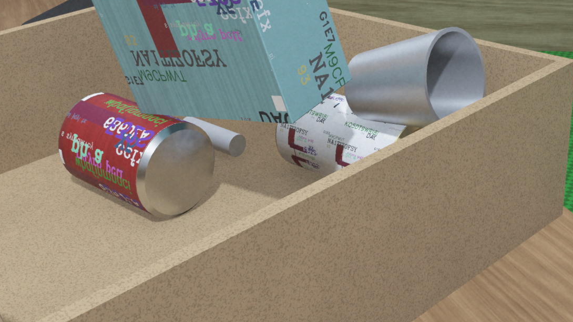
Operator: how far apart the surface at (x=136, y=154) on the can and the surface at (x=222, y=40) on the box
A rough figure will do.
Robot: 13 centimetres
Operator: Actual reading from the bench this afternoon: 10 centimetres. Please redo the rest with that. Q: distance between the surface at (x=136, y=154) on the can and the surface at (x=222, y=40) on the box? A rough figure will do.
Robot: 10 centimetres
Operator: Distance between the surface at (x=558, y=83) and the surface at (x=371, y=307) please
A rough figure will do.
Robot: 17 centimetres
